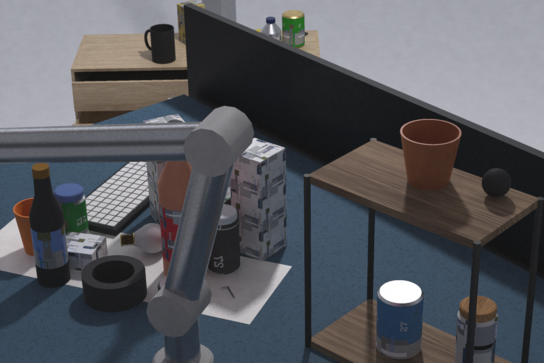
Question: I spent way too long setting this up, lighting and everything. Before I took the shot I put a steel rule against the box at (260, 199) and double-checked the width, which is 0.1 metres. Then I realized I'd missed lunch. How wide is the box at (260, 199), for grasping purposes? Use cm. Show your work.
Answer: True size: about 10.0 cm (given)
Answer: 10.0 cm
